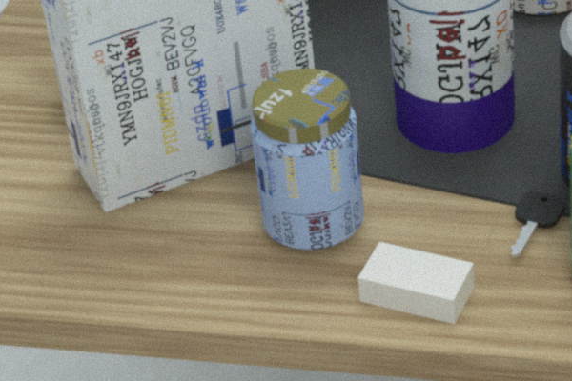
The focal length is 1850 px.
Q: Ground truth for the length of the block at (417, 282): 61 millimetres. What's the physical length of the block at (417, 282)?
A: The answer is 61 millimetres.
